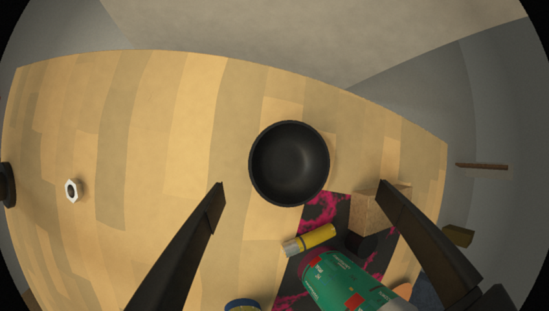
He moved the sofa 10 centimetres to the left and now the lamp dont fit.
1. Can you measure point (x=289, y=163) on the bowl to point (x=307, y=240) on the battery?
8.9 centimetres
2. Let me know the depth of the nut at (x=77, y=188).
11.5 centimetres
